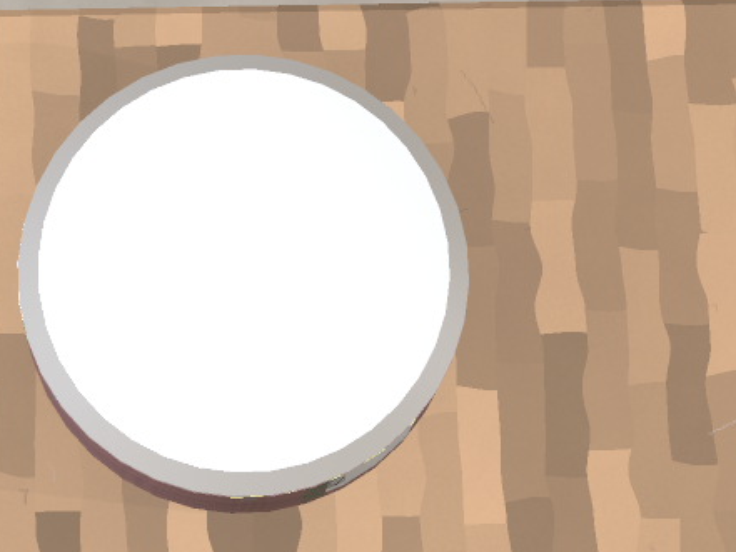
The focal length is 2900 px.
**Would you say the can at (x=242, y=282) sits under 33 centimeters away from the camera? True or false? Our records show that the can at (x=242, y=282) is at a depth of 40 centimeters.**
False

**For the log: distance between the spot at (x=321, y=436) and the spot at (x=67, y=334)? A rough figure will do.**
4 centimeters

